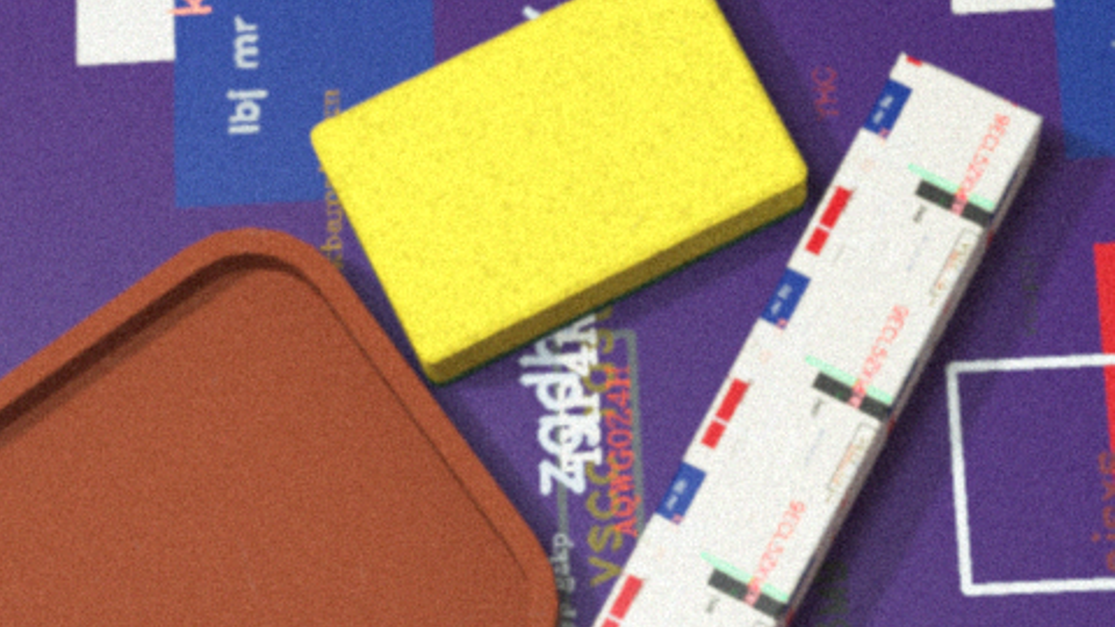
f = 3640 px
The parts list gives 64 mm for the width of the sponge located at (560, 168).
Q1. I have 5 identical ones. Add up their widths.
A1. 320 mm.

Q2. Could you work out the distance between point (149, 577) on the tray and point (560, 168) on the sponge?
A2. 129 mm.

